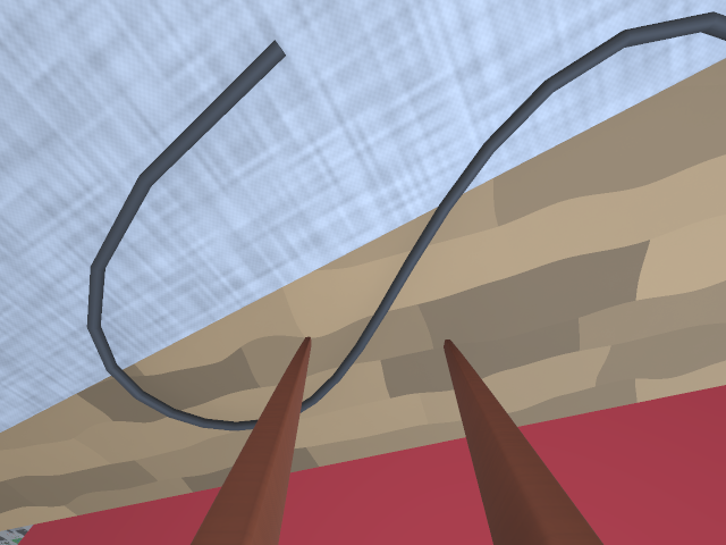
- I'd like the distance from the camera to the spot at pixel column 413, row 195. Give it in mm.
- 114 mm, roughly.
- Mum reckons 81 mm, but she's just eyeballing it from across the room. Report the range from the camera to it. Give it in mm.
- Maybe 114 mm.
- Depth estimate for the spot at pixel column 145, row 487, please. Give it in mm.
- Approximately 204 mm.
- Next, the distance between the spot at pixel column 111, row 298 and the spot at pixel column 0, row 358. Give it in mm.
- I get 75 mm.
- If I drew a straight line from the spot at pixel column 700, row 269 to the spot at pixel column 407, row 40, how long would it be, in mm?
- I get 158 mm.
